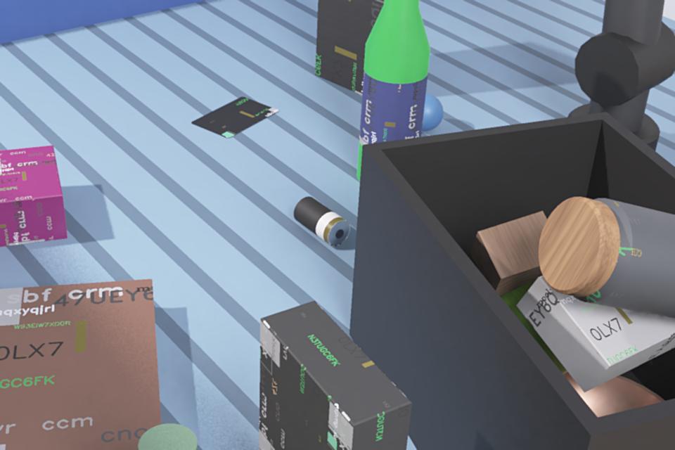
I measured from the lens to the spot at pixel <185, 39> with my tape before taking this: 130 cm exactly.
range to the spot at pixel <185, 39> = 130 cm
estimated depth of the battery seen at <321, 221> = 92 cm
